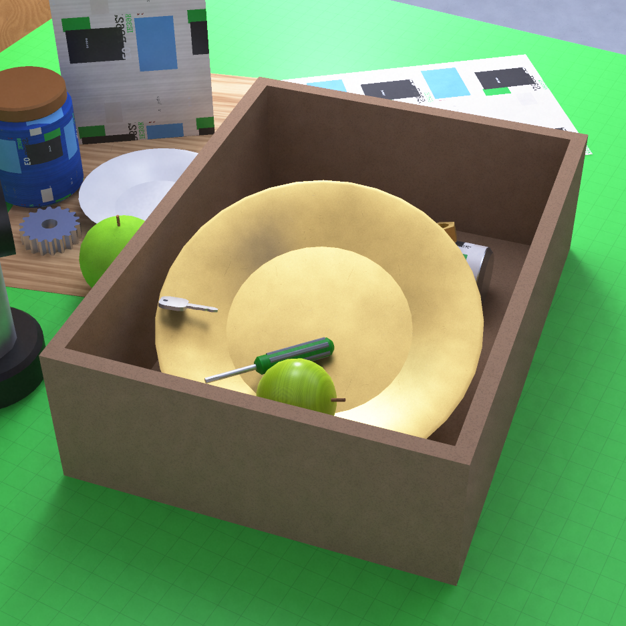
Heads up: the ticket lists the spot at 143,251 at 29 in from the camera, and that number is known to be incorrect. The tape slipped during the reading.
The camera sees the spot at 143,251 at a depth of 36 in.
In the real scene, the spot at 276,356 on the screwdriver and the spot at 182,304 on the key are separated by 3 in, point to point.
